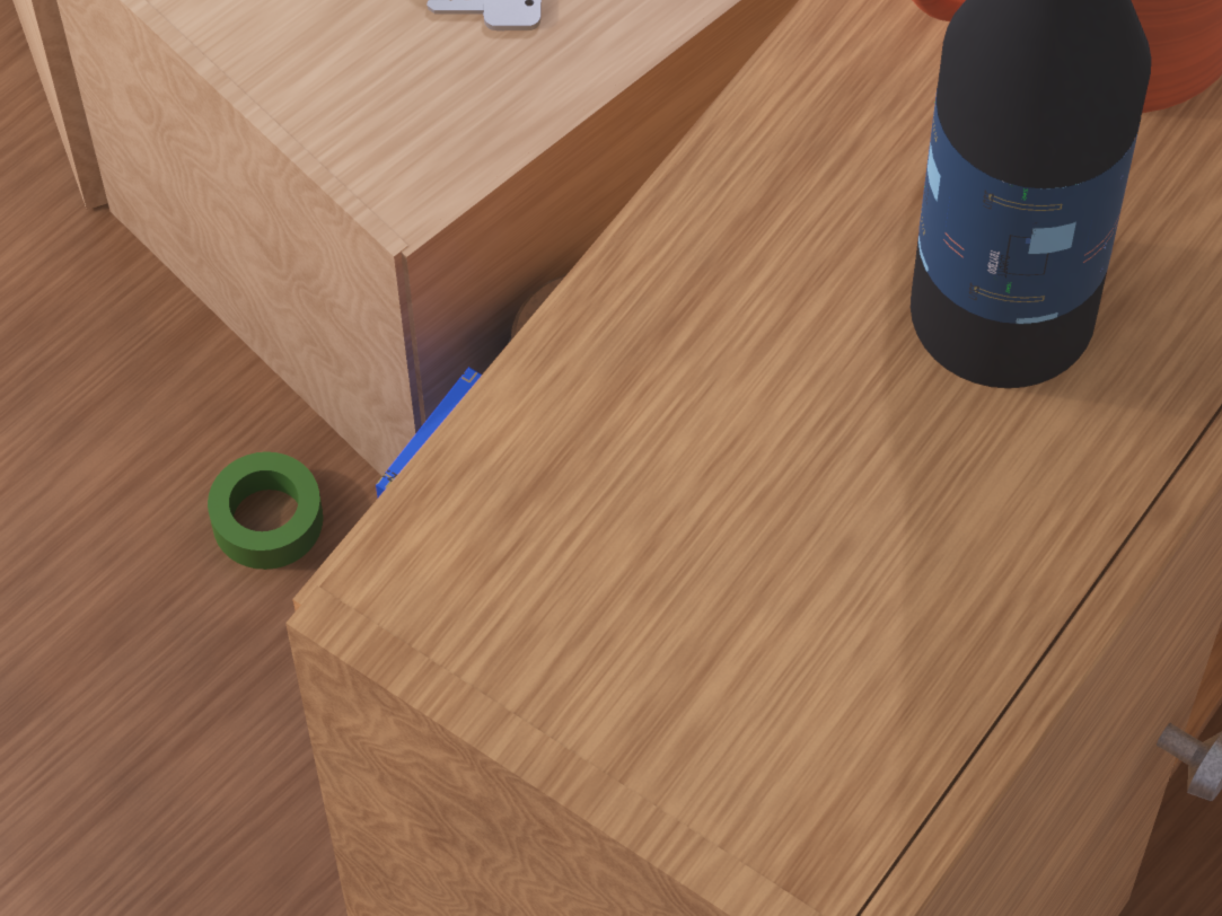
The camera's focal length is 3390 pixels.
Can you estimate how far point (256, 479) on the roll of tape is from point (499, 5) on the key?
0.27 meters
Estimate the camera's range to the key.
1.44 meters
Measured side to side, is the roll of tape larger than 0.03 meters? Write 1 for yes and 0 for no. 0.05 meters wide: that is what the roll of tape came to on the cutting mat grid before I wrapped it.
1
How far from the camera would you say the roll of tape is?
1.55 meters
